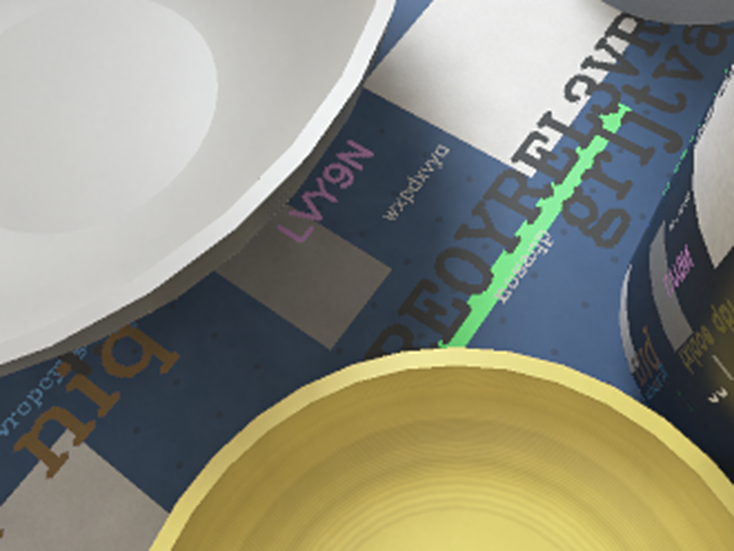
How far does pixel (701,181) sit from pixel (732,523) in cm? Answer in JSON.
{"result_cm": 5.2}
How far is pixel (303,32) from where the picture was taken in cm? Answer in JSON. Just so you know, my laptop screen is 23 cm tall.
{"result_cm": 15.7}
